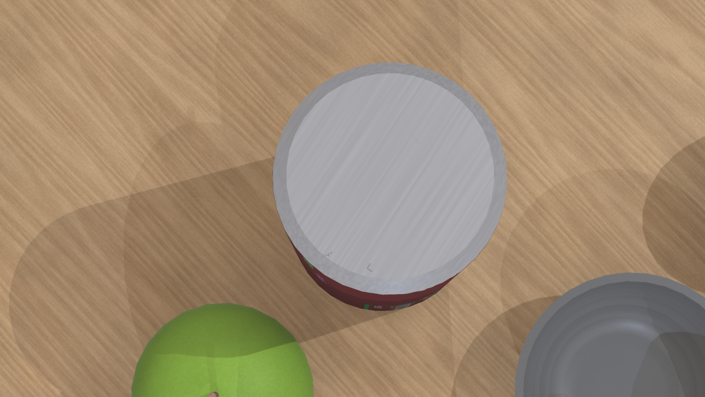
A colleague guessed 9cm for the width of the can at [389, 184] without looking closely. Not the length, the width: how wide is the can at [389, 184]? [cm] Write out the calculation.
Depth ≈ 38.9 cm
Opposite edges: (299, 258), (477, 102)
Span in pixels = sqrt((477 - 299)^2 + (258 - 102)^2) = 237 px
Focal length ≈ 1390 px
True span = depth * span in pixels / focal length = 38.9 * 237 / 1390 = 6.6 cm
